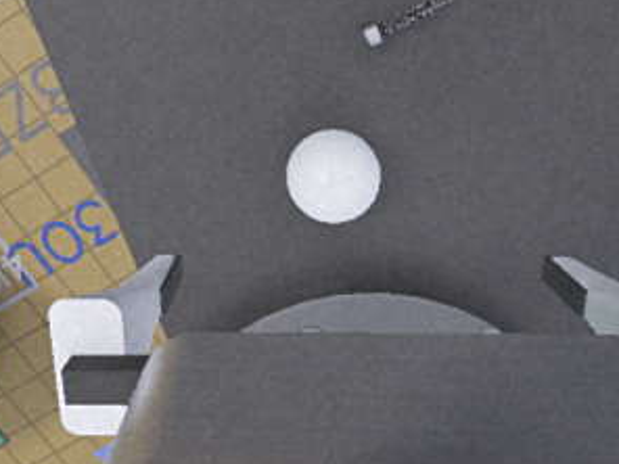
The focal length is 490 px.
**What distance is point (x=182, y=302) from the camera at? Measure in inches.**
10 inches

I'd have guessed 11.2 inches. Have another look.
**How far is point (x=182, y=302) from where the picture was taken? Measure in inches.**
10 inches

